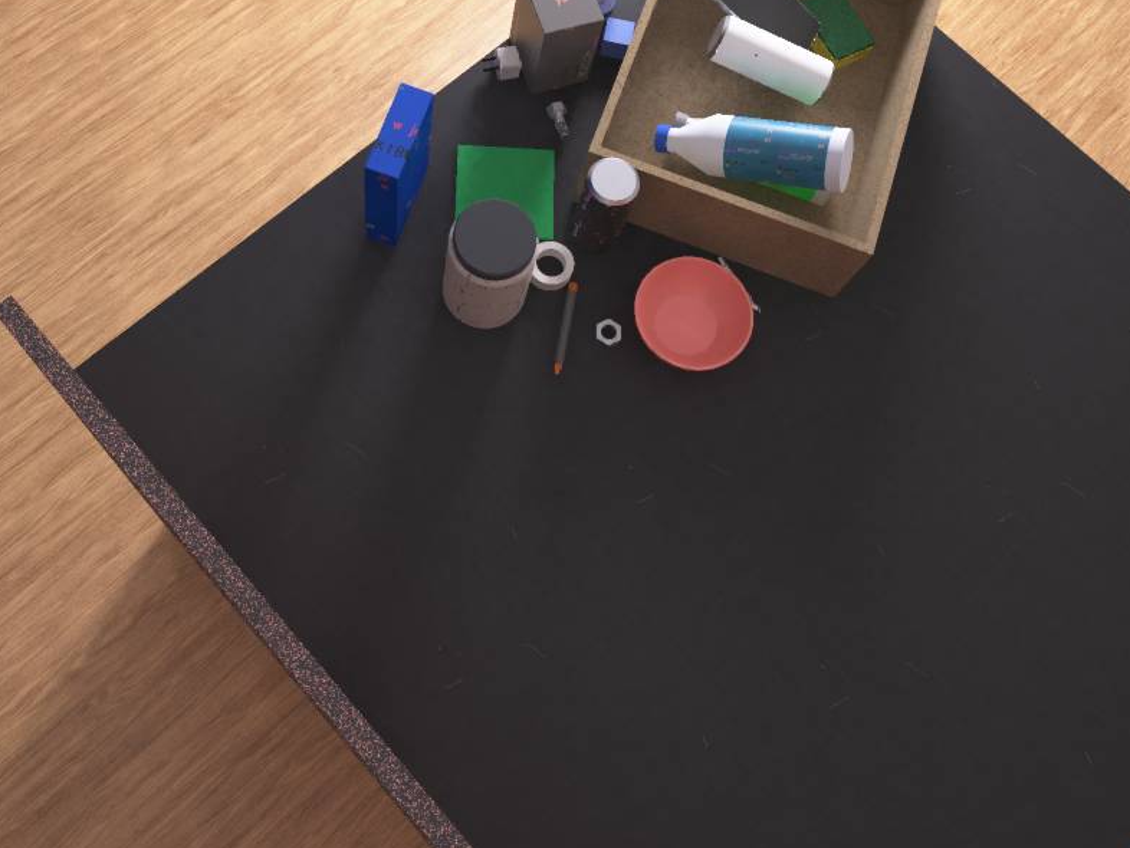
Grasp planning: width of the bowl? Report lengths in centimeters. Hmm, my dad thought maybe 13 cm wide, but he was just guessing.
12 cm.
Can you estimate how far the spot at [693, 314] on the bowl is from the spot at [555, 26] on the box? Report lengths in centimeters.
34 cm.
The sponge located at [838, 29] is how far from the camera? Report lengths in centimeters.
148 cm.
